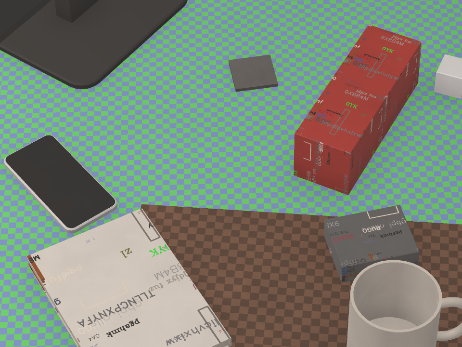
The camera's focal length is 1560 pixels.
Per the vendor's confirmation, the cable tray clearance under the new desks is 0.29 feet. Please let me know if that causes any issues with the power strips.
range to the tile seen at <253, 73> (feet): 6.2
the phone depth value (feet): 5.8
